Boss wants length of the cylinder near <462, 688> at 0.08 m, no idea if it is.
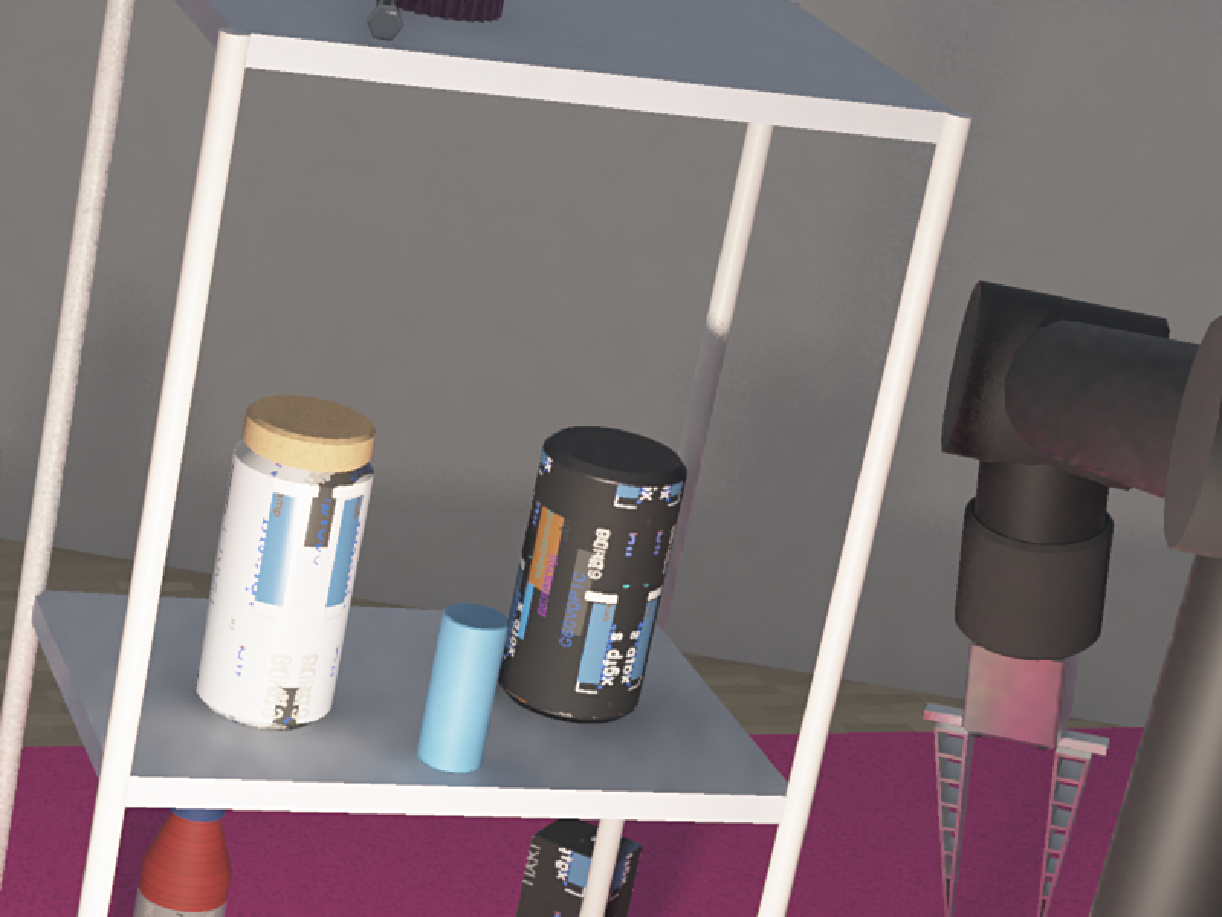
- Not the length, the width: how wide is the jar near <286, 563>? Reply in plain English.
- Looks like 0.06 m.
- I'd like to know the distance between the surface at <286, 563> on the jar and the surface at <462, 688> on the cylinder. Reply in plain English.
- Around 0.09 m.
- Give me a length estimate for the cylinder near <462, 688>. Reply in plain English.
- My estimate is 0.07 m.
